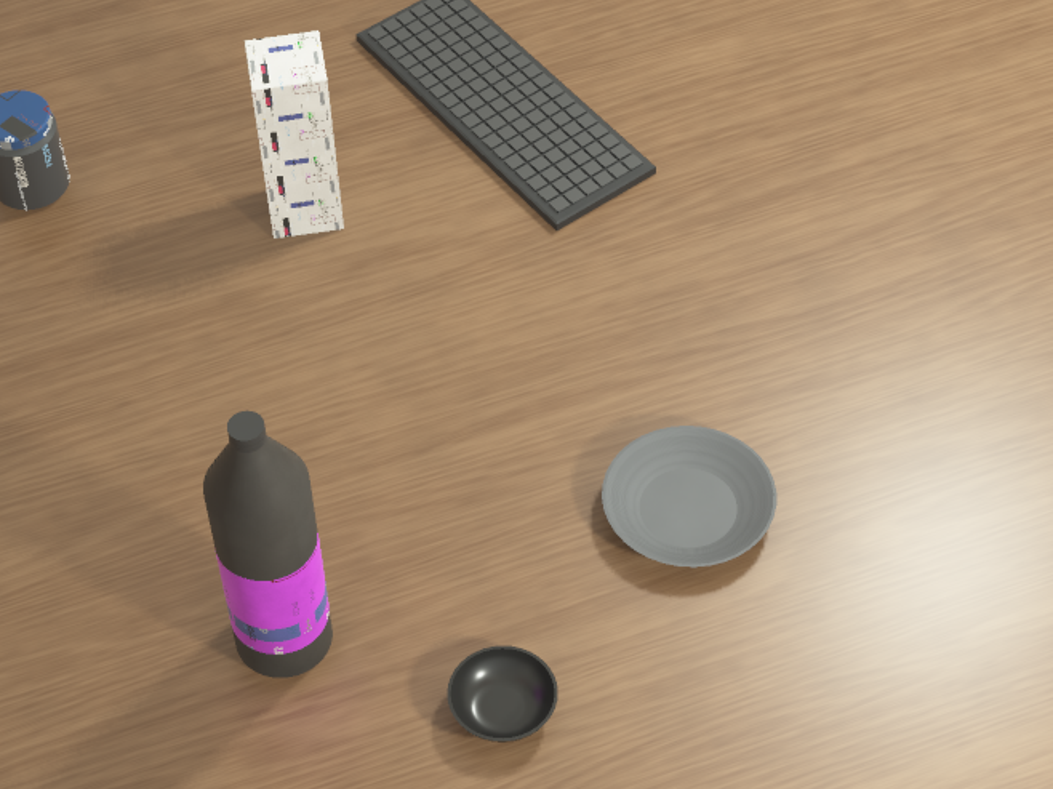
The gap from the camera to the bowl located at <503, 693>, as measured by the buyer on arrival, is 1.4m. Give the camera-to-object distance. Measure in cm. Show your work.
Distance from the camera = 140.0 cm (given)
There's nothing to calculate: the depth is 140.0 cm.
